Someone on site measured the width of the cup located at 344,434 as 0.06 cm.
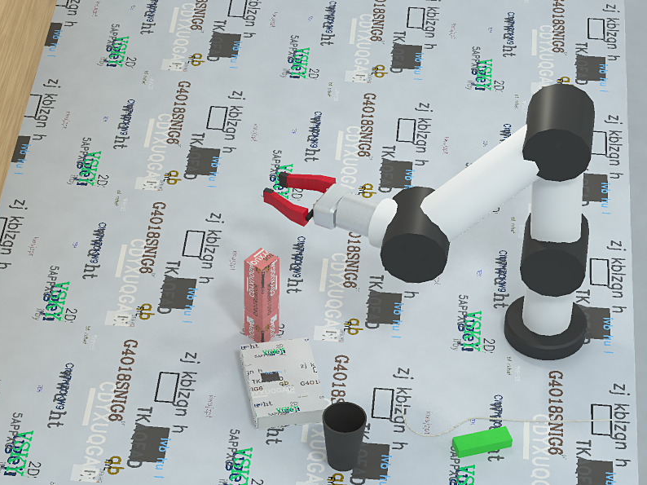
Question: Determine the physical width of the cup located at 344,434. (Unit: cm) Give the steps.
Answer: 0.06 cm can't be right, so I'll go by the picture.
Distance ≈ 360.5 cm
Edge pixels: (324, 436), (363, 436)
Size in pixels = 363 − 324 = 39 px
Focal length ≈ 2210 px
Physical size = distance × size in pixels ÷ focal length = 360.5 × 39 ÷ 2210 = 6.4 cm
